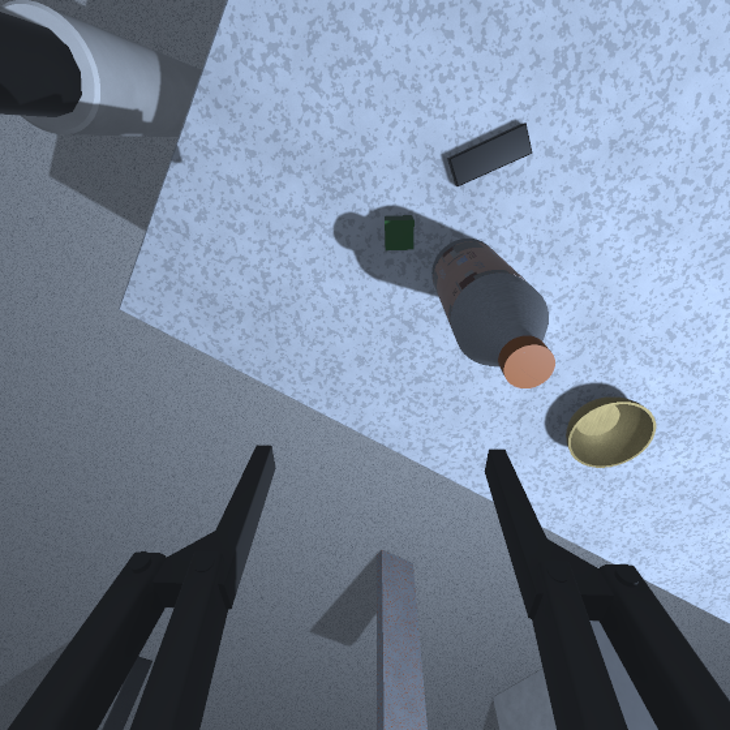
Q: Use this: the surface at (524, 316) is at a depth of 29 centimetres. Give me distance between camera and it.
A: The surface at (524, 316) has a depth from the camera of 29 centimetres.
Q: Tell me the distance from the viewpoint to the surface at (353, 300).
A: The camera is separated from the surface at (353, 300) by 48.5 centimetres.
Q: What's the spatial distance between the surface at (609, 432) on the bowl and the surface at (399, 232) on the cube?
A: The direct distance between the surface at (609, 432) on the bowl and the surface at (399, 232) on the cube works out to 40.9 centimetres.
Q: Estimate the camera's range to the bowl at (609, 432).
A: The distance from the camera to the bowl at (609, 432) is 56.3 centimetres.
